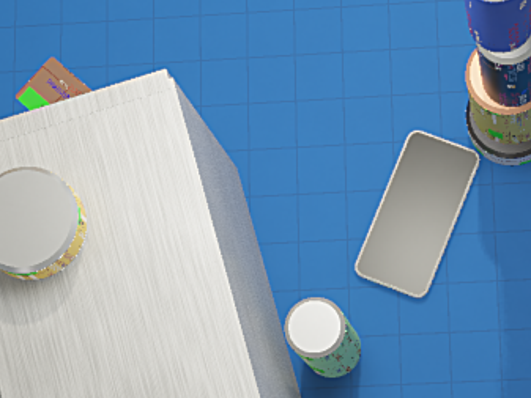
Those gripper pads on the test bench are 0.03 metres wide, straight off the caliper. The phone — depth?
about 1.74 metres
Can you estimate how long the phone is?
about 0.15 metres
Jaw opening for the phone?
about 0.07 metres
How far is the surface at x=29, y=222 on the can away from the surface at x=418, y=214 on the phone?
about 0.43 metres
